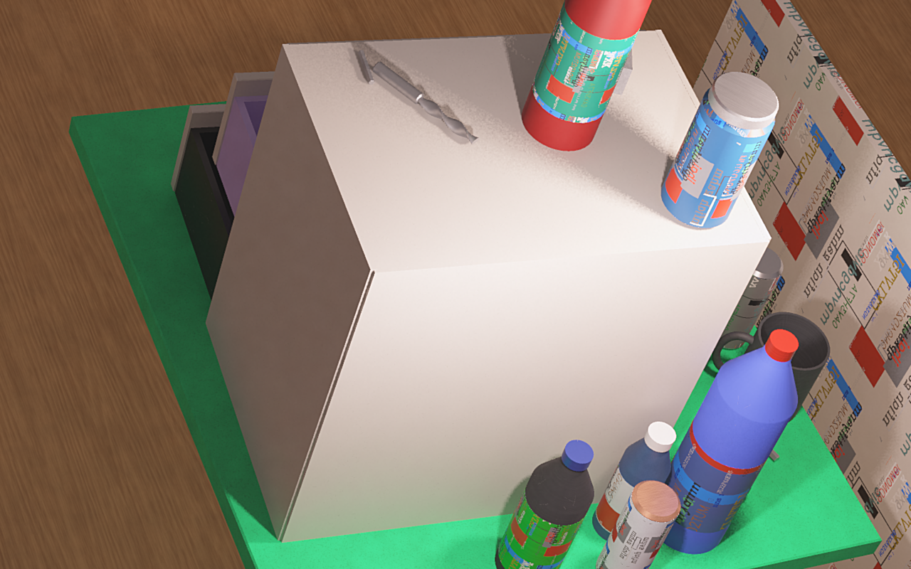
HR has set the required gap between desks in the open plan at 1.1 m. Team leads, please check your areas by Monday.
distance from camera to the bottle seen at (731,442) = 2.5 m
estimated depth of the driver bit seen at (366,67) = 2.3 m
